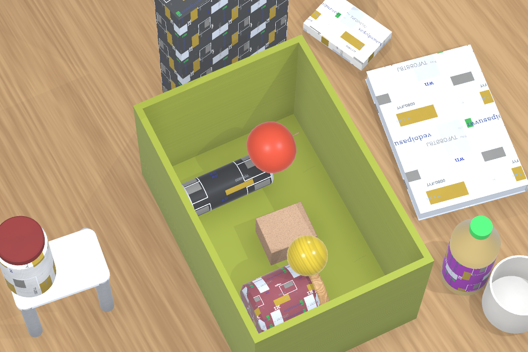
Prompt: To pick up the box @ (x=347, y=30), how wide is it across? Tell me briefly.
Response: The box @ (x=347, y=30): about 0.08 m.

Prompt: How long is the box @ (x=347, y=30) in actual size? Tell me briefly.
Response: Estimated 0.12 m.

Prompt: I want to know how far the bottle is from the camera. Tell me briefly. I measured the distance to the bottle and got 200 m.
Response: It looks closer to 2.07 m, so I'd double-check that 200 m.

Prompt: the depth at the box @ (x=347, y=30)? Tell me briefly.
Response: About 2.36 m.

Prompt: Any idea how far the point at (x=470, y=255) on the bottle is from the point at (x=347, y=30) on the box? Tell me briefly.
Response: Roughly 0.46 m in a straight line.

